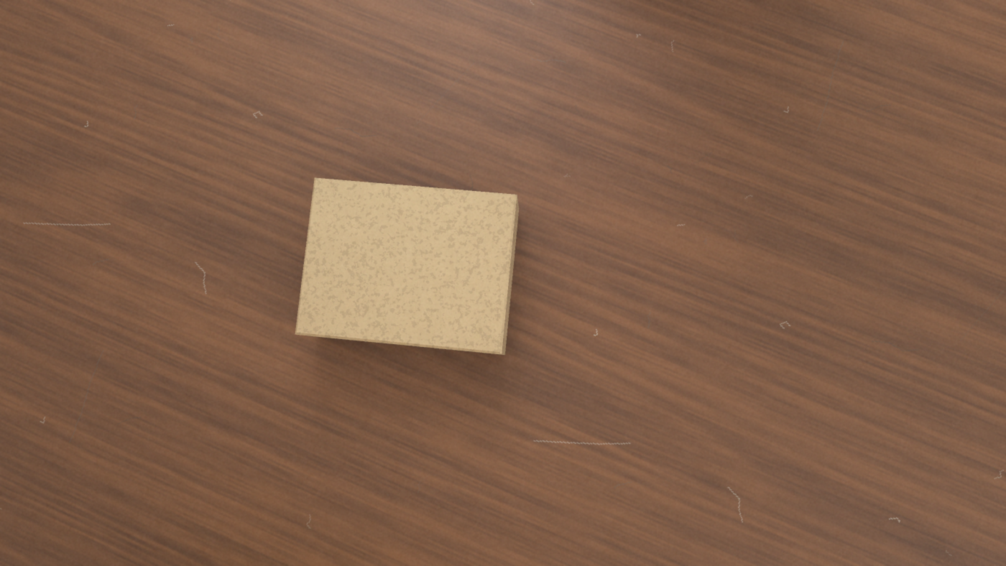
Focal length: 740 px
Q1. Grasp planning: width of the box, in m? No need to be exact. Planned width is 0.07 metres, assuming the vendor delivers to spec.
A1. 0.08 metres

